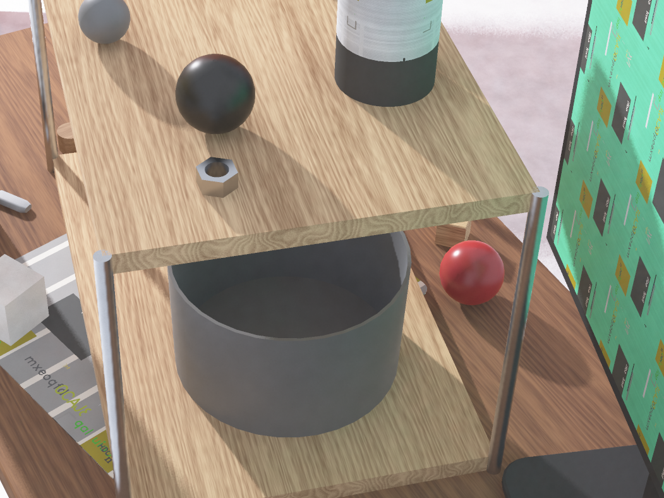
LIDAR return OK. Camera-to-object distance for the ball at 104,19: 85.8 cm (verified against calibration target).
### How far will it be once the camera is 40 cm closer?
Going by the figure you gave, it's 45.8 cm.

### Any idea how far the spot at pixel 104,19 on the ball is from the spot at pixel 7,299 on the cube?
The vector from the spot at pixel 104,19 on the ball to the spot at pixel 7,299 on the cube has a length of 22.6 cm.

